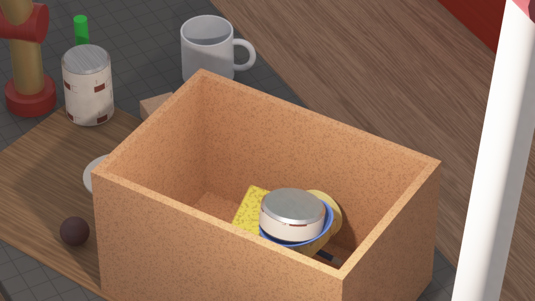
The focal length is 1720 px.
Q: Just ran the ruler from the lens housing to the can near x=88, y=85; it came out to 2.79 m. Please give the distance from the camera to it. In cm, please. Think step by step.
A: Distance ≈ 279.0 cm (from the question)
Answer: 279.0 cm
